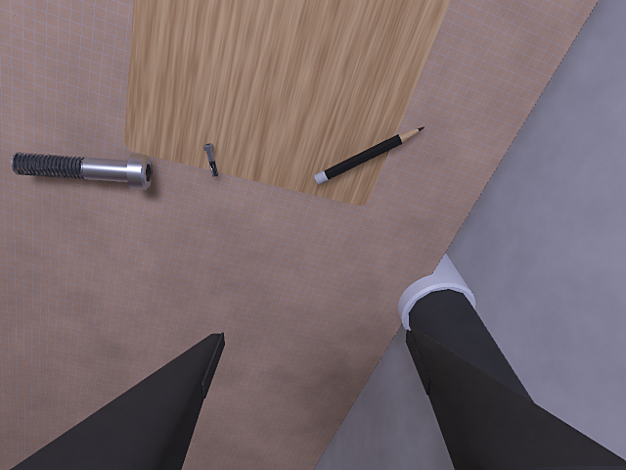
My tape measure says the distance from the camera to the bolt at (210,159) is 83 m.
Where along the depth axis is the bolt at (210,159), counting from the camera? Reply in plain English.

83 m can't be right. It looks like about 0.369 m.

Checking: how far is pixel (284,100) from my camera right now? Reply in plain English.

Estimated at 0.355 m.

